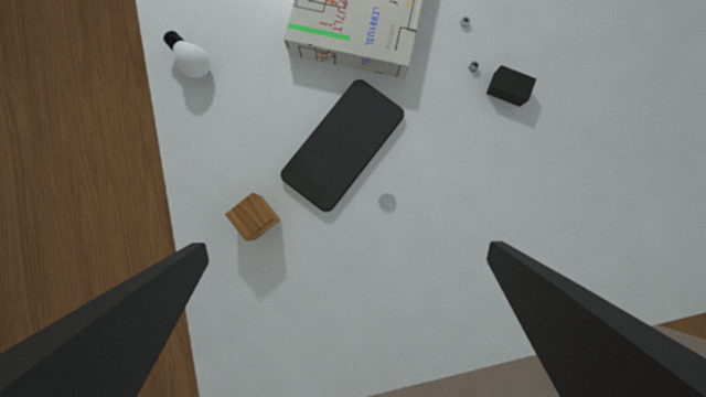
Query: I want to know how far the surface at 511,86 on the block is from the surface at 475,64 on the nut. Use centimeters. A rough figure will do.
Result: Approximately 5 centimetres.
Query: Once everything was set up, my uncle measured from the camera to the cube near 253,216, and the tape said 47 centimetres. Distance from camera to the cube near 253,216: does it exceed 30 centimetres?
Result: Yes.
